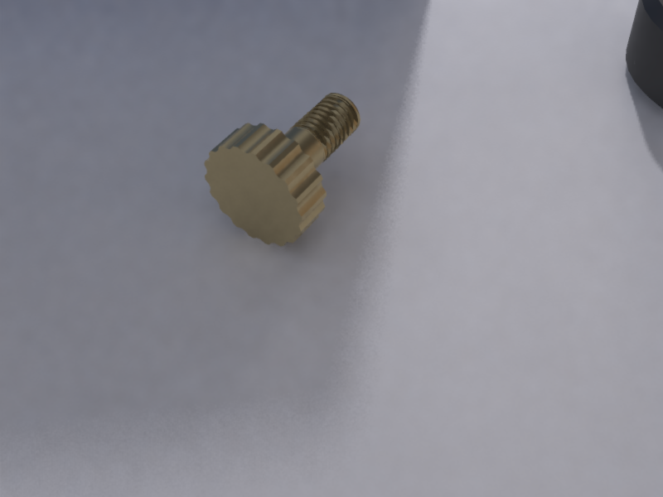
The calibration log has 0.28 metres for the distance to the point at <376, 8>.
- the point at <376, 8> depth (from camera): 0.28 metres
